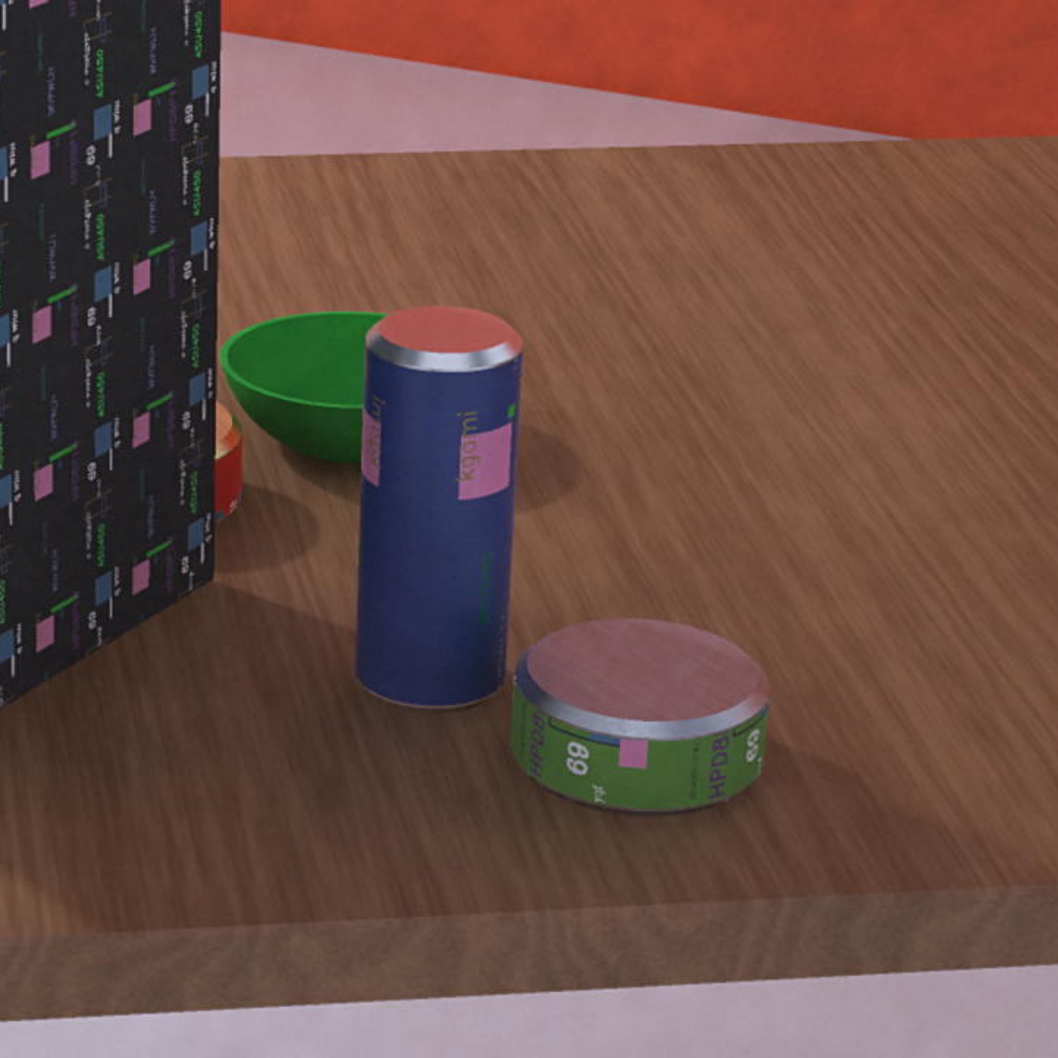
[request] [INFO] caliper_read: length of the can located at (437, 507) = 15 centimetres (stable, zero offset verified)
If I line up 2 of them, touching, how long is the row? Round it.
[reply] 30 centimetres.
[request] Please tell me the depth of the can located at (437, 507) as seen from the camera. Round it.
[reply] 124 centimetres.
